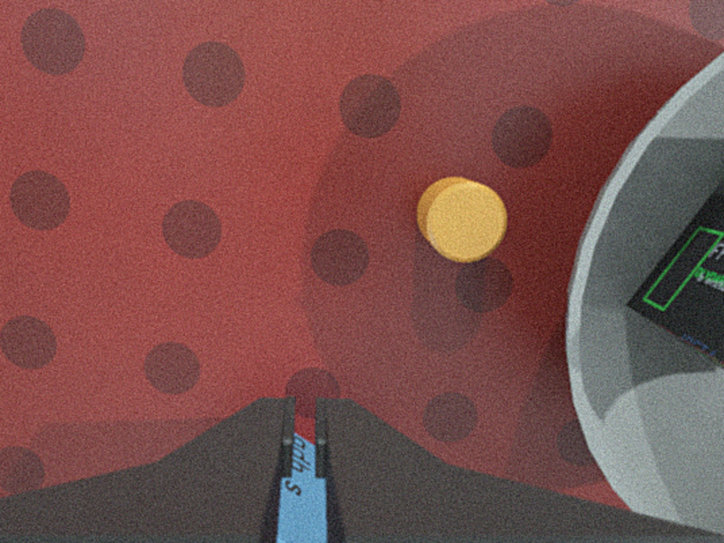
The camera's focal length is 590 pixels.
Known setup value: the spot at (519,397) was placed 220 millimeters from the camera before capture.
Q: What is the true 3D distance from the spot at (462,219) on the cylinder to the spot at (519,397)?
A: 80 millimeters
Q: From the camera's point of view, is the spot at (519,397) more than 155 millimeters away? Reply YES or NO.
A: YES
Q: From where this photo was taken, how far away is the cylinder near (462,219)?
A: Depth: 179 millimeters.
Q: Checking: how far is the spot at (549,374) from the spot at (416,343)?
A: 50 millimeters
